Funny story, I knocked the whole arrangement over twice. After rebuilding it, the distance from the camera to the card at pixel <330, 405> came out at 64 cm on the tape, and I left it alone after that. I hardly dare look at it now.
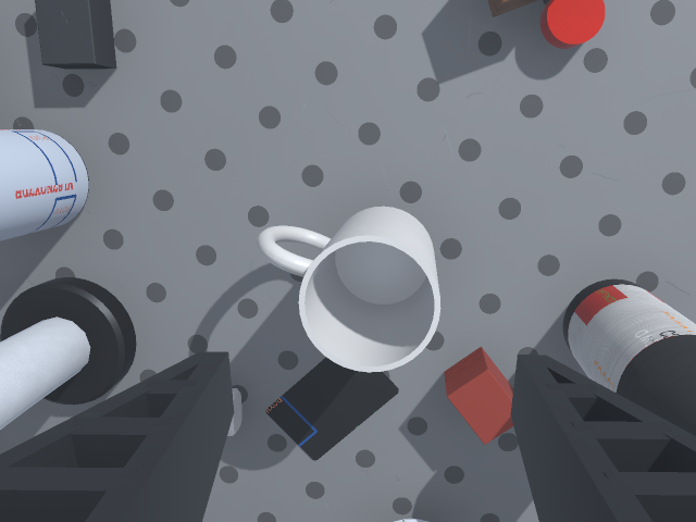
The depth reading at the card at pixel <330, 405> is 64 cm.
